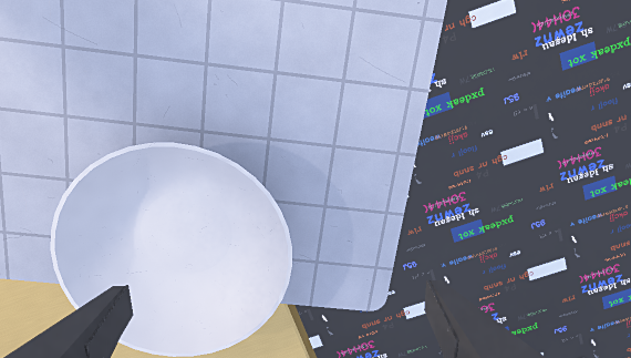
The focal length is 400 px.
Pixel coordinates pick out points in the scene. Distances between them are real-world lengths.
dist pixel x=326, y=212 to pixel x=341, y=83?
10.5 cm
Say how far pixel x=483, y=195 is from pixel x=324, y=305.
80.2 cm
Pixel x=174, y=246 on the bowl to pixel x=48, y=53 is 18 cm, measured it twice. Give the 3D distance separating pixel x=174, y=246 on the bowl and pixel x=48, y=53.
18 cm
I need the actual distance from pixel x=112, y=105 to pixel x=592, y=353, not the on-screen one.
151.2 cm
